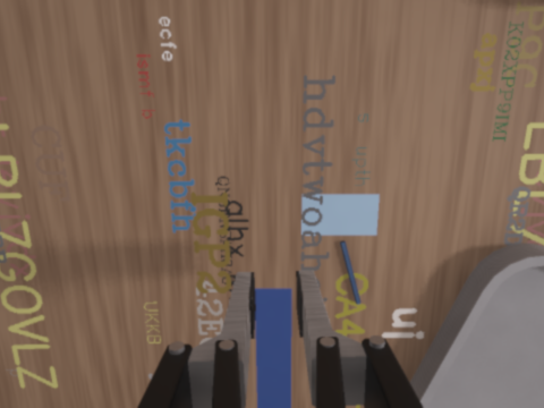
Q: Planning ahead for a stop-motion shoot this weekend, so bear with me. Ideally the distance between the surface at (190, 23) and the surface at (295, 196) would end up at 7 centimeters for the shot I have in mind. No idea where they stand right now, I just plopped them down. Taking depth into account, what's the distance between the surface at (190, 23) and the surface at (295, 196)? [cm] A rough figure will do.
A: ~9 centimeters
